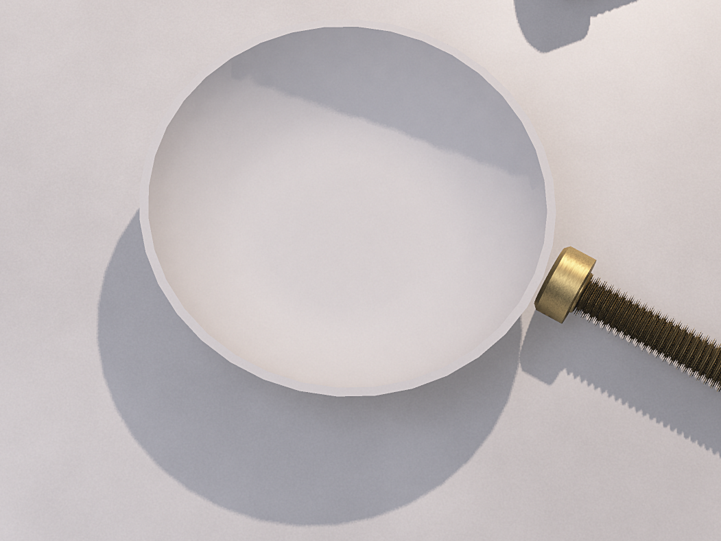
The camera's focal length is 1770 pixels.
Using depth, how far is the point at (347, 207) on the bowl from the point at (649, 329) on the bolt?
11.3 cm

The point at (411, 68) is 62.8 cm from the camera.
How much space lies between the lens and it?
62.8 cm

